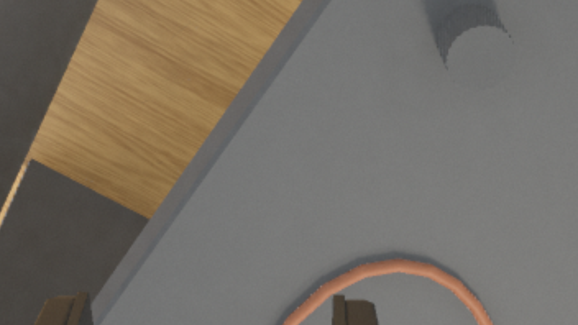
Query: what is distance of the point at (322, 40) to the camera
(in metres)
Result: 0.32 metres.
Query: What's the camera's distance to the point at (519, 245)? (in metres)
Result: 0.366 metres.
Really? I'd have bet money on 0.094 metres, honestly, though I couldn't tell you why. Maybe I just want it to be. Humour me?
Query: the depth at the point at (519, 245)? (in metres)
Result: 0.366 metres.
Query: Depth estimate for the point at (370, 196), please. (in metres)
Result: 0.352 metres.
